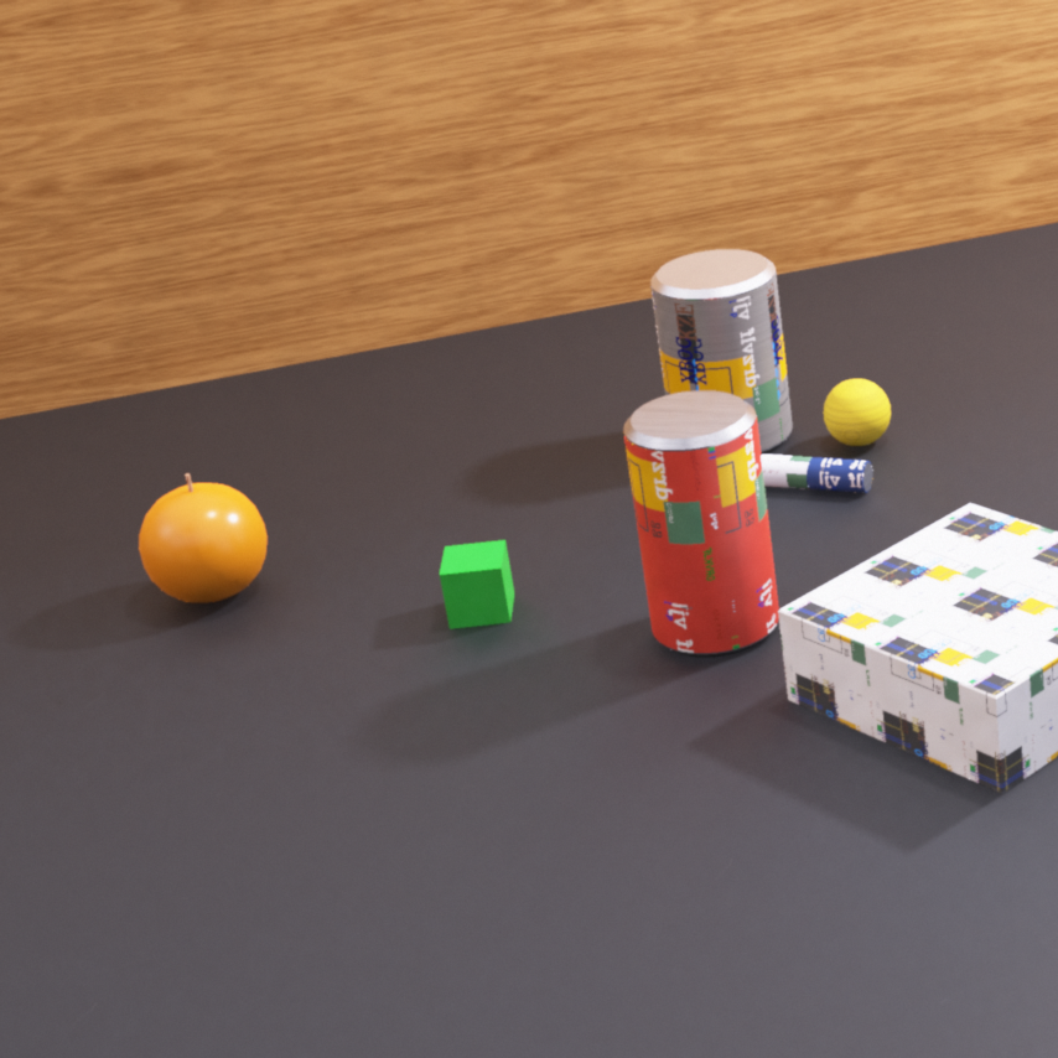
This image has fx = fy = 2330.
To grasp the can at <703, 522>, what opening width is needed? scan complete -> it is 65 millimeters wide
65 millimeters.
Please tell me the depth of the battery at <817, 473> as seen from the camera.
1338 millimeters.
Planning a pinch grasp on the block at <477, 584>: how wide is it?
37 millimeters.
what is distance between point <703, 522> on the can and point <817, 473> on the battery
202 millimeters.
